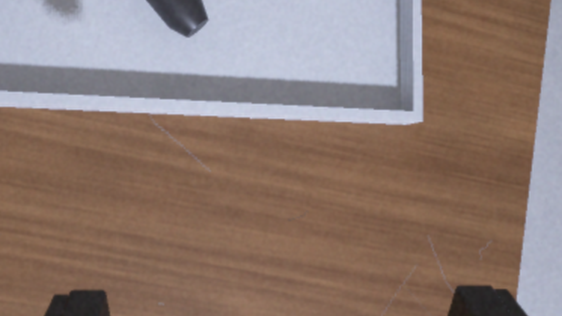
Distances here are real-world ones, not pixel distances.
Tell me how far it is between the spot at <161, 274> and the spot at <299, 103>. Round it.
8cm
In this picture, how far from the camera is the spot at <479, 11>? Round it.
21cm
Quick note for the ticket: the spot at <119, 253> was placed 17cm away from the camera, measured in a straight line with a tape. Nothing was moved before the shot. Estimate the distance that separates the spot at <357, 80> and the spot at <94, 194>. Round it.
11cm
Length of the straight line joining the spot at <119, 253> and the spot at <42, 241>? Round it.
3cm
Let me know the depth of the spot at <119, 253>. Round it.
17cm
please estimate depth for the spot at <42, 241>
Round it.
16cm
